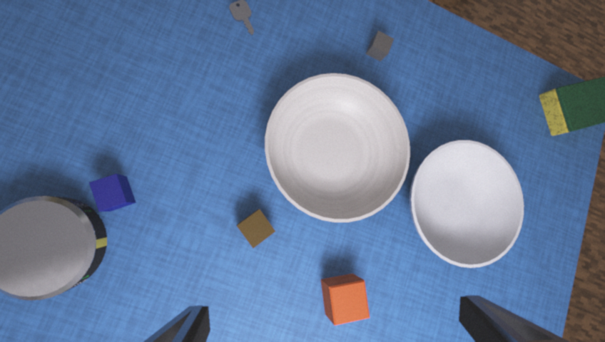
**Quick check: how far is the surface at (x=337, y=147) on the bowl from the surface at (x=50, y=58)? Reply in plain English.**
Straight-line distance, the surface at (x=337, y=147) on the bowl to the surface at (x=50, y=58): 30 cm.

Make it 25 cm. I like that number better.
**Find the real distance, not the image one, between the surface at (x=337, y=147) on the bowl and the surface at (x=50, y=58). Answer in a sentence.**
Measured in 3D, the distance from the surface at (x=337, y=147) on the bowl to the surface at (x=50, y=58) is 30 cm.

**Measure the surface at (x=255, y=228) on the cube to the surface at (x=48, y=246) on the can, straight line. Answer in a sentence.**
The 3D distance between the surface at (x=255, y=228) on the cube and the surface at (x=48, y=246) on the can comes to 17 cm.

